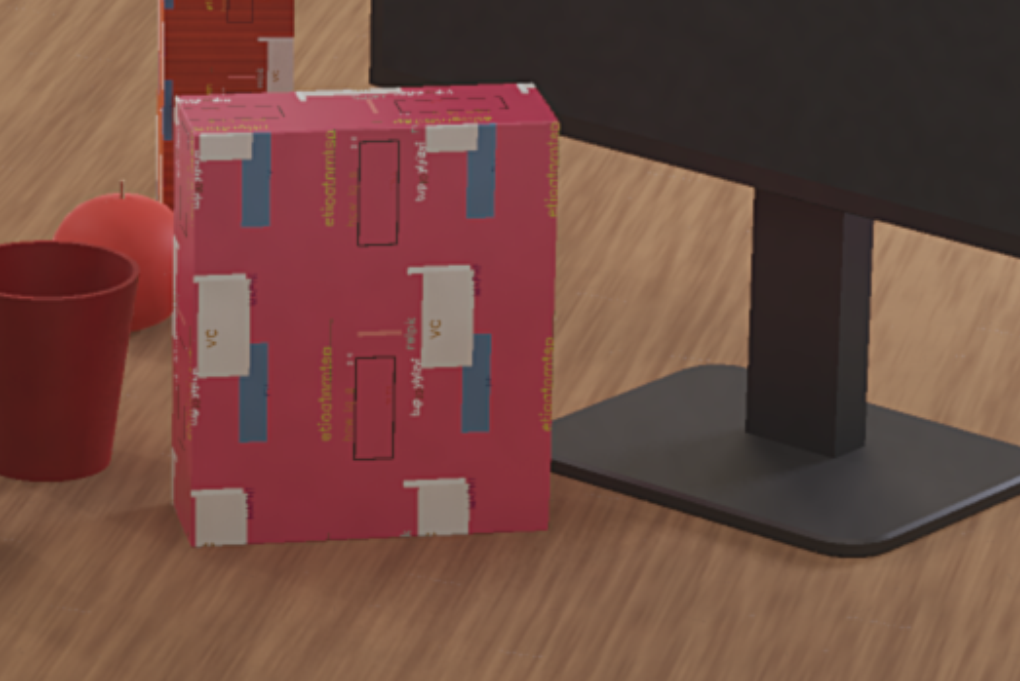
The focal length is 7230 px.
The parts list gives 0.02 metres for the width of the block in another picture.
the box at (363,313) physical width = 0.18 metres
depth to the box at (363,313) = 3.4 metres
